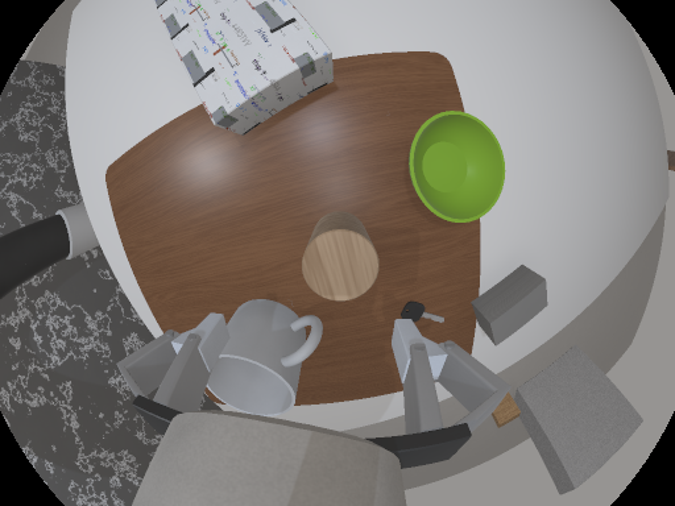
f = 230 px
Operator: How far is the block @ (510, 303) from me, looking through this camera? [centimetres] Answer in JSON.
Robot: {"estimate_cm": 19.6}
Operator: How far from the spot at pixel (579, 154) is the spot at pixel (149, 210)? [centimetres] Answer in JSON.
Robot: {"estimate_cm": 55.9}
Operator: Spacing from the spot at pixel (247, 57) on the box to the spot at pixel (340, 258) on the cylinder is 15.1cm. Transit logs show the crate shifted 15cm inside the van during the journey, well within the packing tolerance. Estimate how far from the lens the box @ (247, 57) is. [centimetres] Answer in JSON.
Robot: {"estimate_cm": 10.7}
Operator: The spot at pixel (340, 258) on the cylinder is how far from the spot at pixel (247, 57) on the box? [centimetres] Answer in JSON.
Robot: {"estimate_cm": 15.1}
